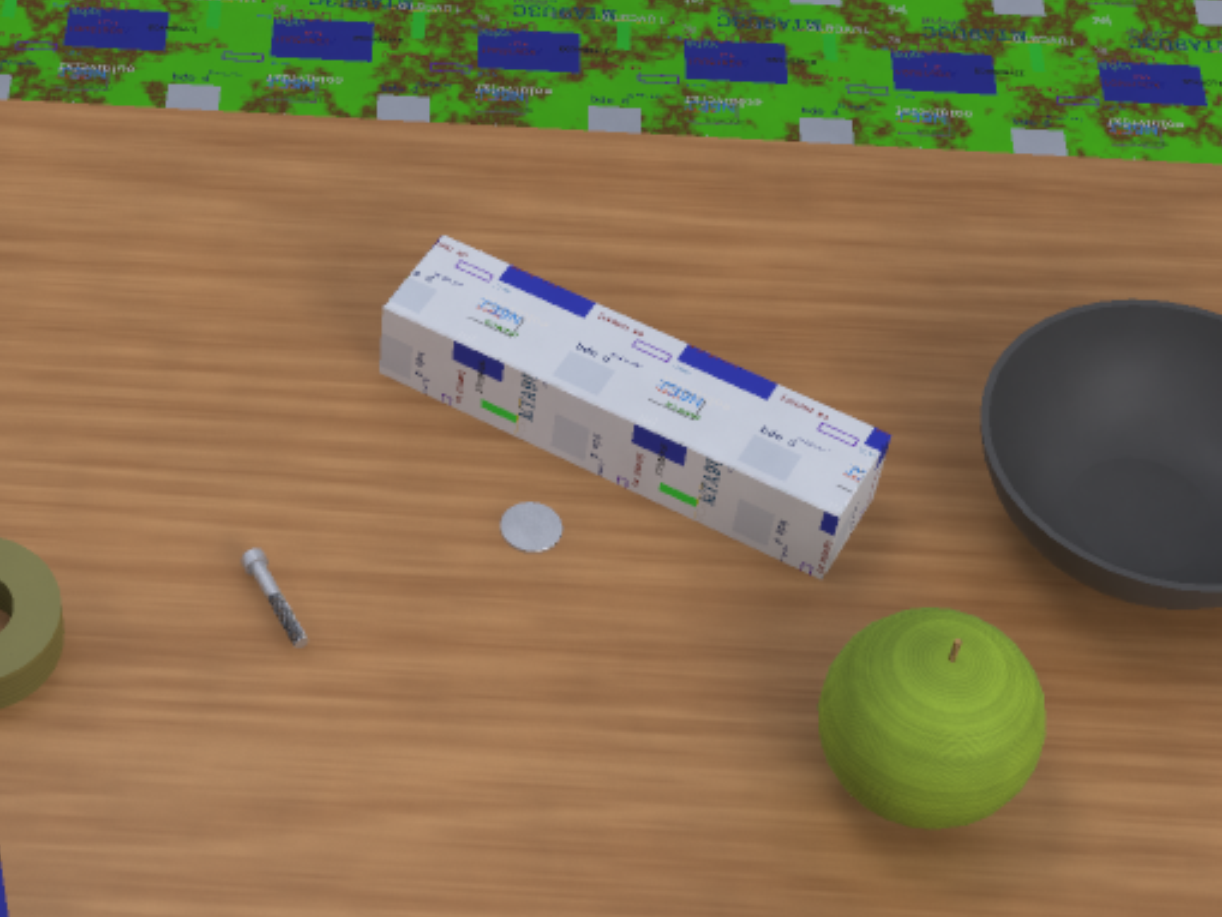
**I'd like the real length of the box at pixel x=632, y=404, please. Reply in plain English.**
The span of the box at pixel x=632, y=404 along its longest direction is 19.3 cm.

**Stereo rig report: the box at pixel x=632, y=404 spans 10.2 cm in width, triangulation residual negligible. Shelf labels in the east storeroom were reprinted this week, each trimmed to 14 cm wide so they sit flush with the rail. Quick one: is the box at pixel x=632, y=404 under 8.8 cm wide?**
No

